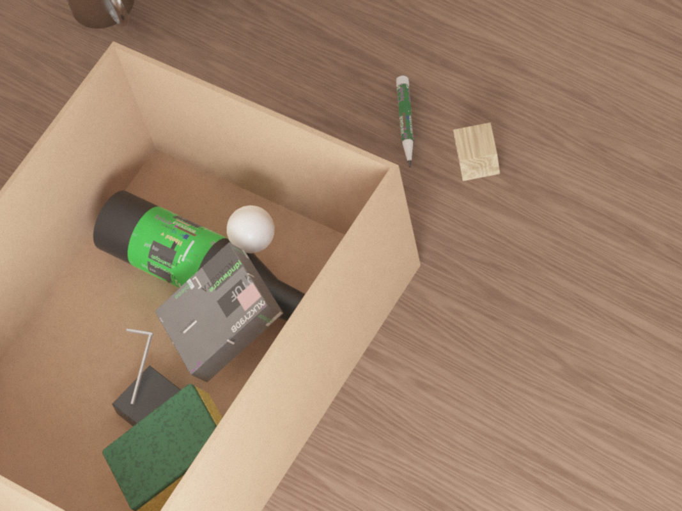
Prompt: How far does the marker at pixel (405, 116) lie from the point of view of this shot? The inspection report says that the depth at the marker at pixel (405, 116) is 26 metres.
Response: Roughly 1.93 metres. The 26 metres figure must have the wrong number or unit.

